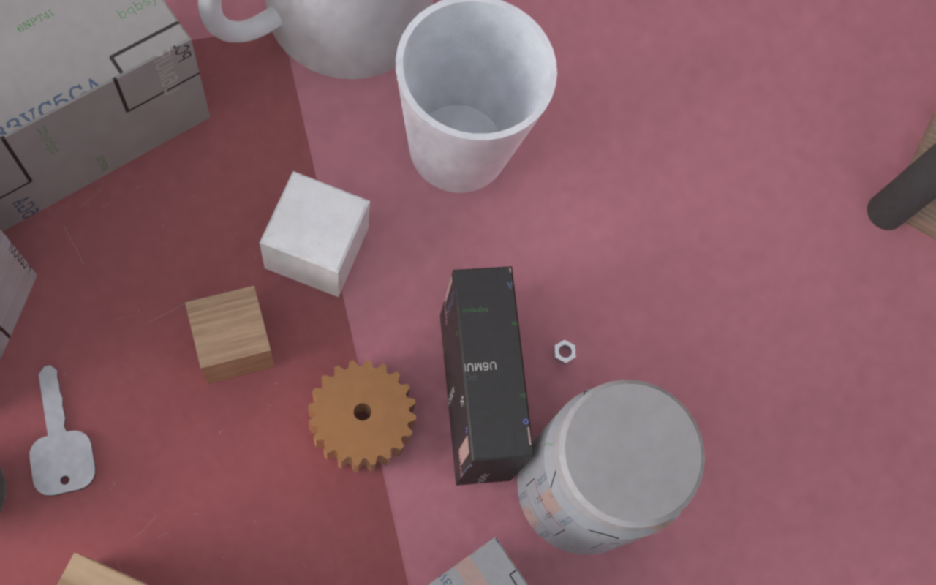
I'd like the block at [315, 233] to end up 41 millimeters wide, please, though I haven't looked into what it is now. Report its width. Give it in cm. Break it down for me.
Depth ≈ 50.5 cm
Edge pixels: (272, 216), (358, 251)
Size in the image = √((358 − 272)² + (251 − 216)²) = 93 px
Focal length ≈ 1130 px
Actual size = depth × size in the image ÷ focal length = 50.5 × 93 ÷ 1130 = 4.2 cm
